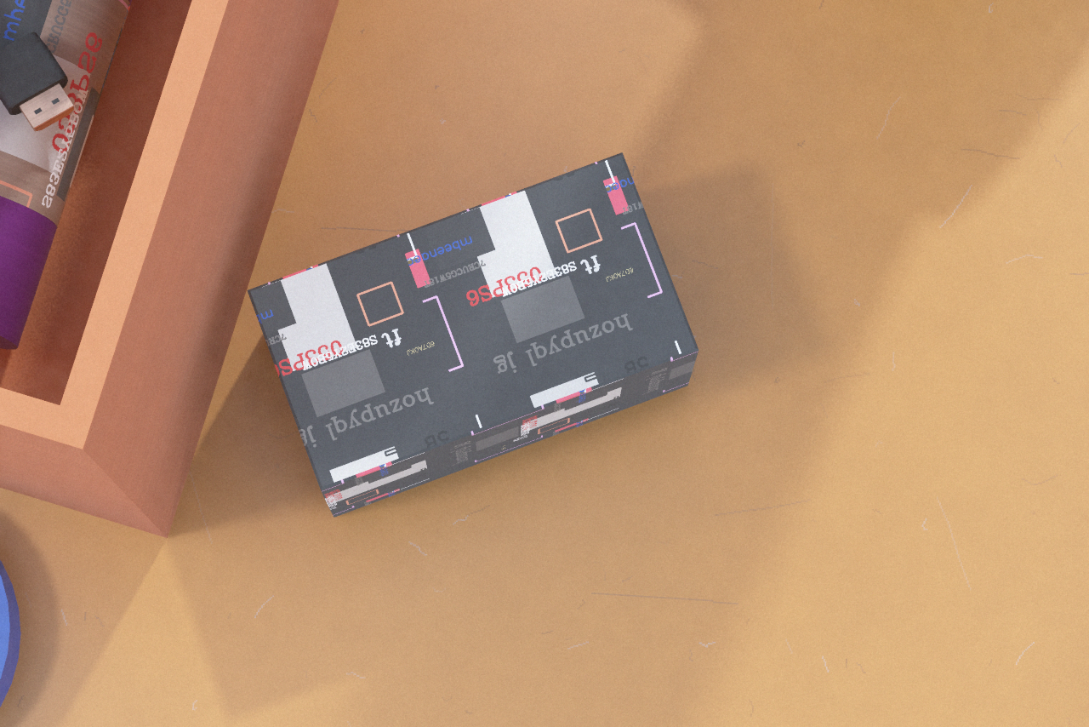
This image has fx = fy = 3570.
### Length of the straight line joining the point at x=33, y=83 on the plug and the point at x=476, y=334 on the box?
0.156 m

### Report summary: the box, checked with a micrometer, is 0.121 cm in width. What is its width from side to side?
0.121 cm can't be right. It looks like about 0.121 m.

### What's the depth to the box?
1.073 m

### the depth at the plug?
1.087 m

